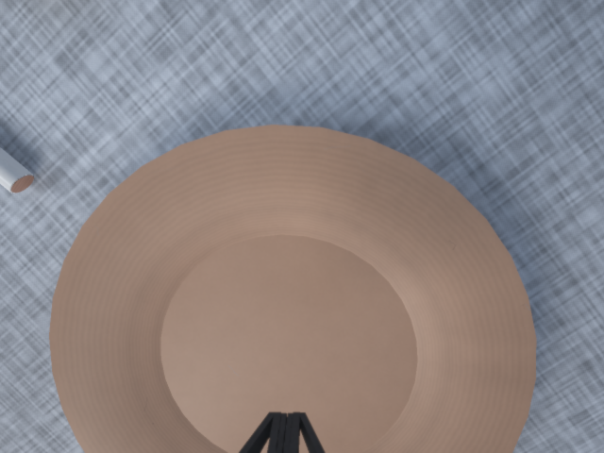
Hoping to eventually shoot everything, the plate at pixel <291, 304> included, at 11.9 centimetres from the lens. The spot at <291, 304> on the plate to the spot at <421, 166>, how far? 7.5 centimetres.
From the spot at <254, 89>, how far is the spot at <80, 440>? 16.5 centimetres.
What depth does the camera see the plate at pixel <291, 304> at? 15.6 centimetres.
